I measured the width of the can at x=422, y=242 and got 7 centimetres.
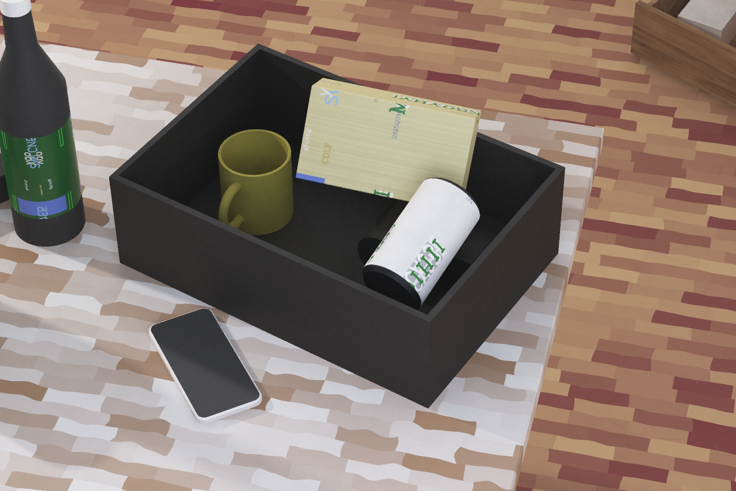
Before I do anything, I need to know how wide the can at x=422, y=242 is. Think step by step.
Actual size = 7.0 cm (as stated)
So the width is 7.0 cm.
